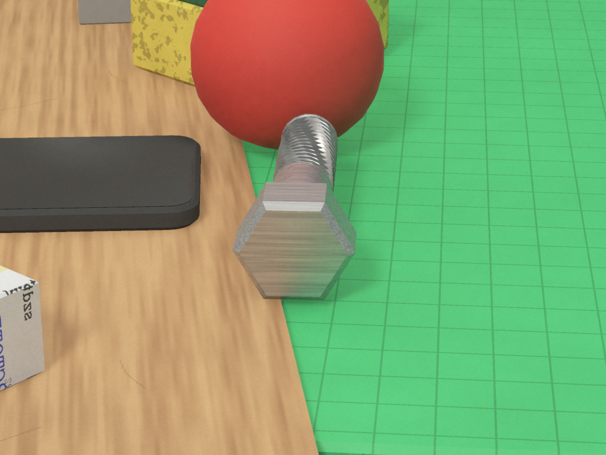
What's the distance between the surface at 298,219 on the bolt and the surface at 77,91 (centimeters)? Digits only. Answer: 22
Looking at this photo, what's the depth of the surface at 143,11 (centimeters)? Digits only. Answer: 69
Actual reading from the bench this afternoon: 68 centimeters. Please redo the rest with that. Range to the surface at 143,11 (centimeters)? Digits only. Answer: 68
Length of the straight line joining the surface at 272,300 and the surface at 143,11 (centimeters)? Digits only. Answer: 22
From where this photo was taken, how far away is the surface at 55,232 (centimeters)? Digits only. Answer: 54
